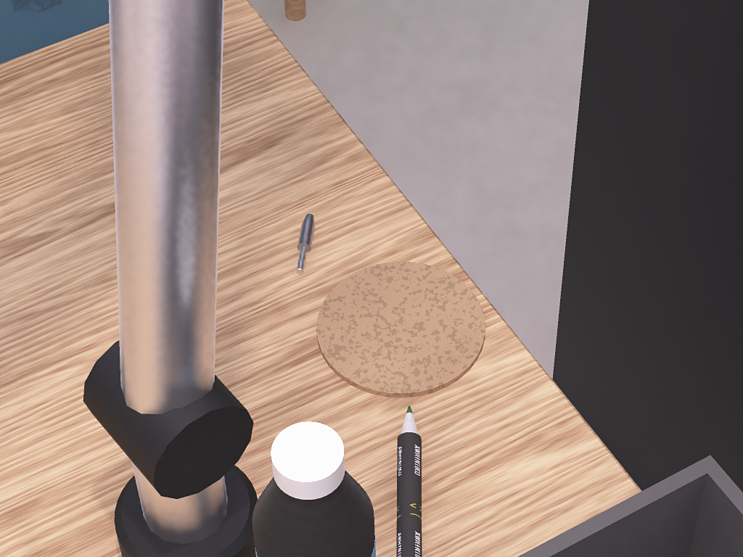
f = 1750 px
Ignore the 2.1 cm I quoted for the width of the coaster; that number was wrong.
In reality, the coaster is 9.3 cm wide.
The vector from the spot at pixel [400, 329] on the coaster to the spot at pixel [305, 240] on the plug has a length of 8.4 cm.
